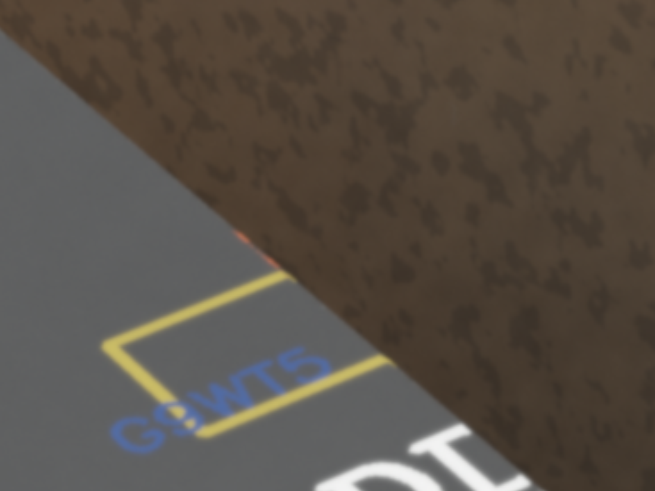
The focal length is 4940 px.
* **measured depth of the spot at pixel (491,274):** 45.2 cm
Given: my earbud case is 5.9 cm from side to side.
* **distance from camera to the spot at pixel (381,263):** 46.5 cm
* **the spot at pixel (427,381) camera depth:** 46.7 cm
